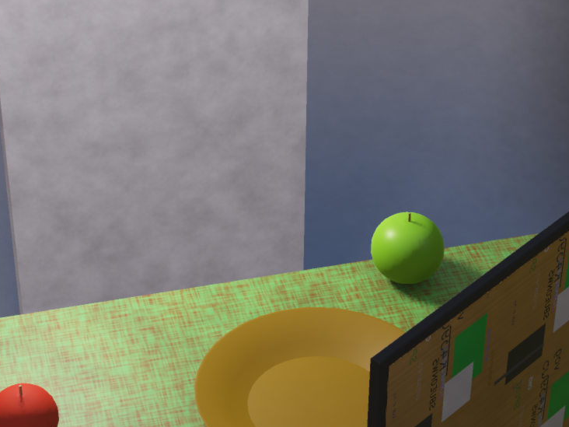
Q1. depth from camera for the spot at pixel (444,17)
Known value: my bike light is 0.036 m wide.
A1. About 4.1 m.

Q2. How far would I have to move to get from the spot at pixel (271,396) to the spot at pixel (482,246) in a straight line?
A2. About 0.3 m.

